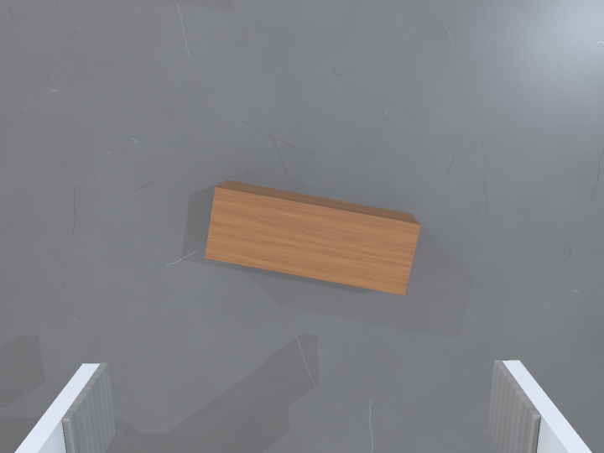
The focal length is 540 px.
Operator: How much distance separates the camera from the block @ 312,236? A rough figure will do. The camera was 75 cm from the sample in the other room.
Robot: That's 20 cm.
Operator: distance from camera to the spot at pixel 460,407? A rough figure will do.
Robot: Estimated at 24 cm.
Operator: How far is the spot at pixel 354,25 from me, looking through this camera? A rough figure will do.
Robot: Looks like 21 cm.
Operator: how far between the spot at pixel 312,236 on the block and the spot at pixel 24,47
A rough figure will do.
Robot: Looks like 14 cm.
